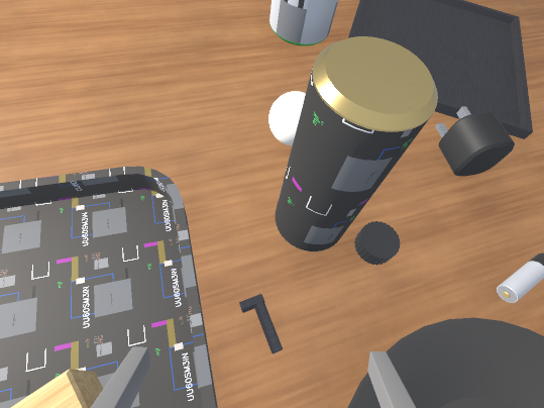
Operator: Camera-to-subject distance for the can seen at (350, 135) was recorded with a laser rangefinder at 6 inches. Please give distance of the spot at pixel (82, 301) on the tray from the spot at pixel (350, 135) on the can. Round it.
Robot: From the spot at pixel (82, 301) on the tray to the spot at pixel (350, 135) on the can it is 9 inches.
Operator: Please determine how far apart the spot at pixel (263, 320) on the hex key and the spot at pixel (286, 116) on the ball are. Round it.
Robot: Straight-line distance, the spot at pixel (263, 320) on the hex key to the spot at pixel (286, 116) on the ball: 7 inches.
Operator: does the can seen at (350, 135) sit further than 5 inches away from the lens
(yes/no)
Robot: Yes
